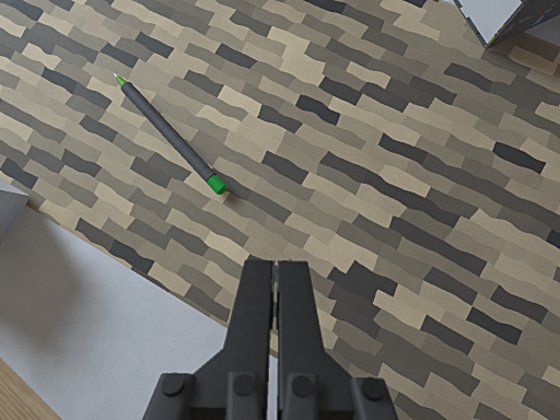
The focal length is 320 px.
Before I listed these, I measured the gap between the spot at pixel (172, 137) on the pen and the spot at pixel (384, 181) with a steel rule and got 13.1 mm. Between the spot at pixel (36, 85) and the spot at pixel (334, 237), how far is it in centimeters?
22.4 cm.
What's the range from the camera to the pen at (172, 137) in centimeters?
19.3 cm.
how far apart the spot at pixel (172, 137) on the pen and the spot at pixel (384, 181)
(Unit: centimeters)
It looks closer to 13.1 cm, so I'd double-check that 13.1 mm.
